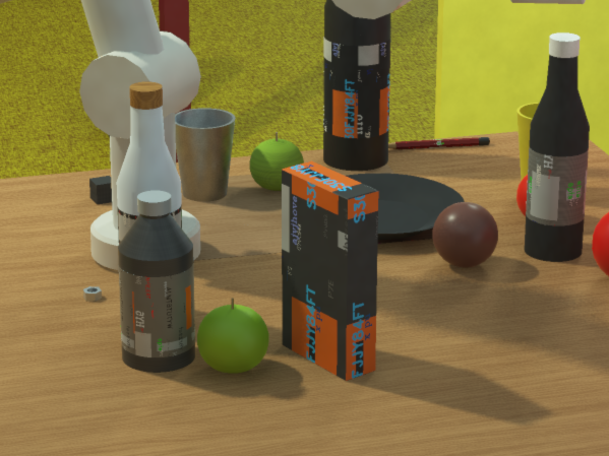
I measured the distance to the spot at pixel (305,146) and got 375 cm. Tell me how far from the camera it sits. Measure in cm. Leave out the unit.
375
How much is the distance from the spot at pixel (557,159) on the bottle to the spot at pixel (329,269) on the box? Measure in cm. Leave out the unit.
26
